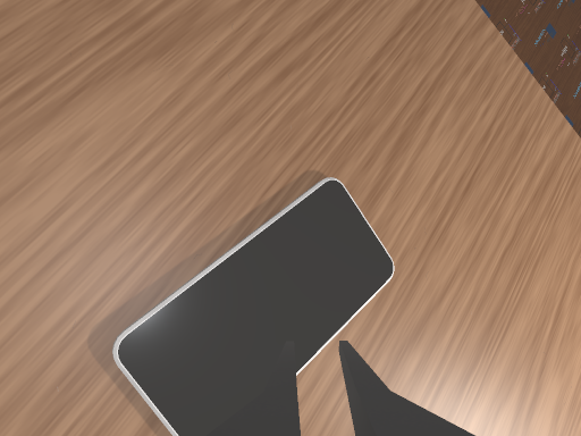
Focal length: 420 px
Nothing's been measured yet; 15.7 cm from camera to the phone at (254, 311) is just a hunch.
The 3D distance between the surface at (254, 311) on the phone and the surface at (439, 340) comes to 13.6 cm.
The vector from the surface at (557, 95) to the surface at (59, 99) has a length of 166.1 cm.
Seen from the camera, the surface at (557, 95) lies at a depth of 145.6 cm.
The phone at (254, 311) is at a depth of 22 cm.
